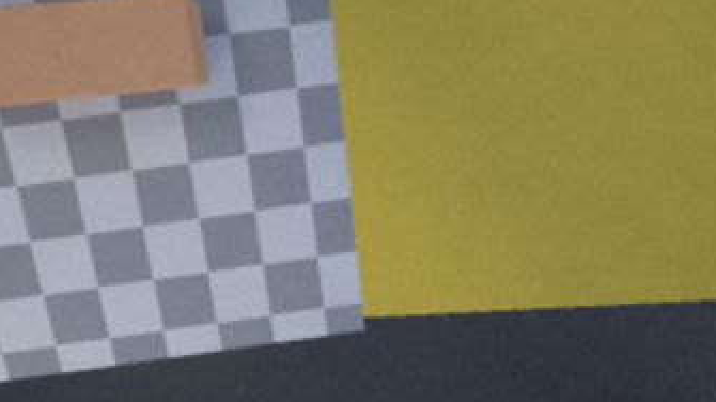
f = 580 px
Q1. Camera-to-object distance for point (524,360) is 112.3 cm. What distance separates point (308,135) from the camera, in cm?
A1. 31.2

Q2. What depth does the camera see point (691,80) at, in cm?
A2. 34.2

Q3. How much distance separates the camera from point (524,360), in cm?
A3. 112.3

